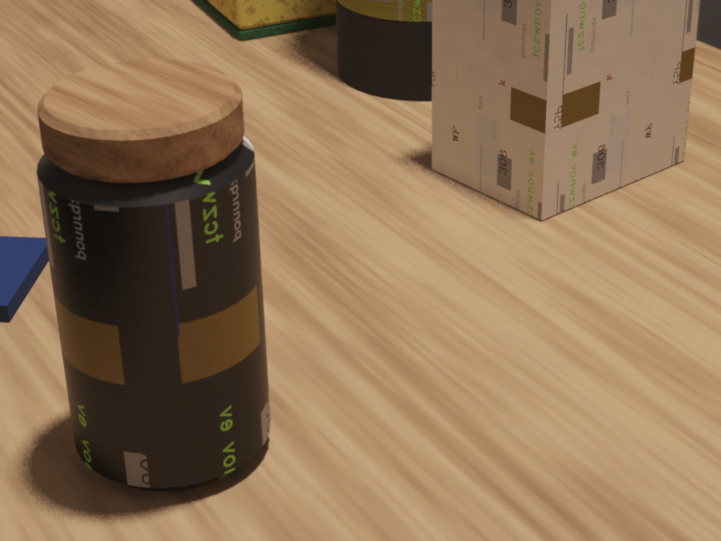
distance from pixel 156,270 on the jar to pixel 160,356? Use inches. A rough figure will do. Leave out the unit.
1

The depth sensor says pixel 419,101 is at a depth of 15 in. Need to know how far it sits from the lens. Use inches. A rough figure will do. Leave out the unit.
15

